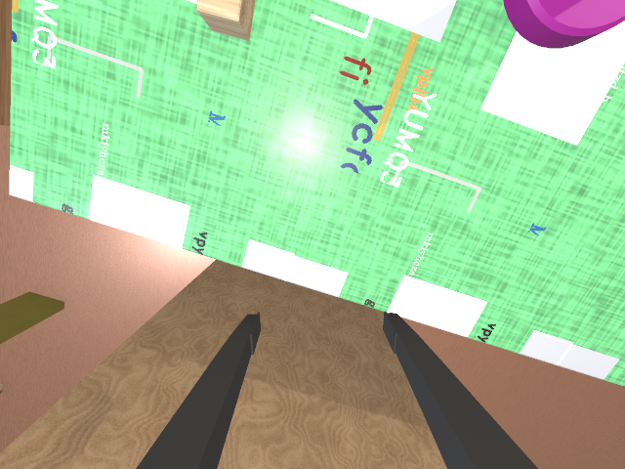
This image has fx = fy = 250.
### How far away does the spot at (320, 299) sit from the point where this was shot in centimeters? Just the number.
90.6

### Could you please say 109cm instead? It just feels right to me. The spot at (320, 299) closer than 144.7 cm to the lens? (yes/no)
Yes.

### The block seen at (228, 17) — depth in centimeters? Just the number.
15.6

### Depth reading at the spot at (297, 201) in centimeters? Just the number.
21.1

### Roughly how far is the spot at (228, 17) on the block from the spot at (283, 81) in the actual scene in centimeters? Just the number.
4.9

